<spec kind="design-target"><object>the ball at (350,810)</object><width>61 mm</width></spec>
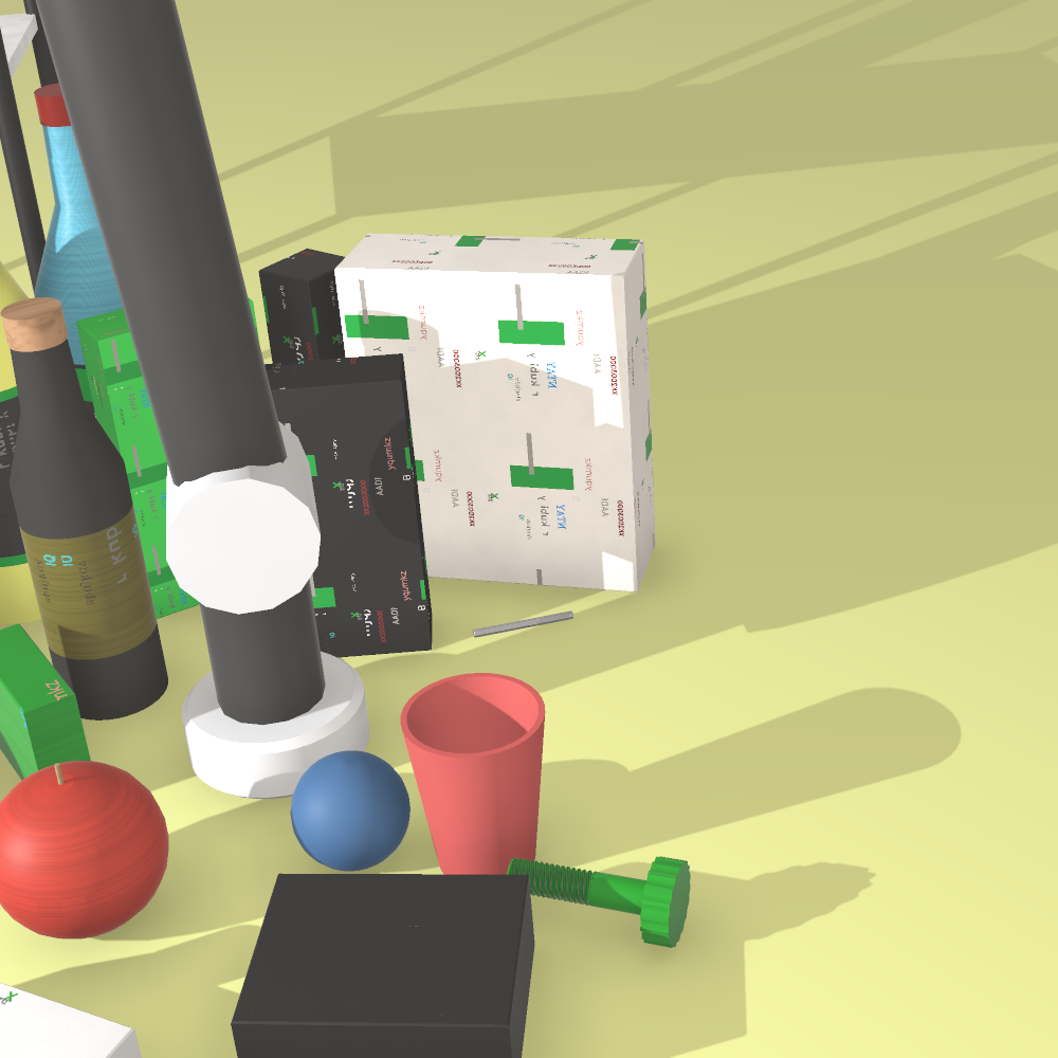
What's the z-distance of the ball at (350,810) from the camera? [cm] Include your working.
True span ~ 5.5 cm
Edges: (297, 784), (403, 837)
Apparent span = sqrt((403 - 297)**2 + (837 - 784)**2) = 119 px
Focal length ~ 1750 px
Depth = focal length * true span / apparent span = 1750 * 5.5 / 119 = 80.9 cm
